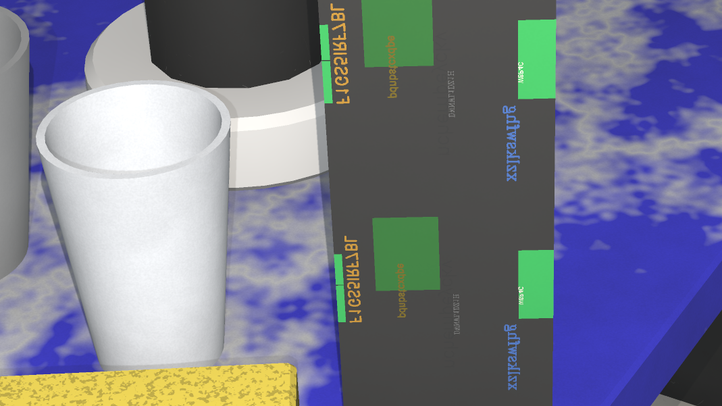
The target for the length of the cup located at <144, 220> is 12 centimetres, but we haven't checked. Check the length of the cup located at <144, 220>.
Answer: 10.2 centimetres.
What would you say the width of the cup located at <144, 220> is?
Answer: 5.7 centimetres.
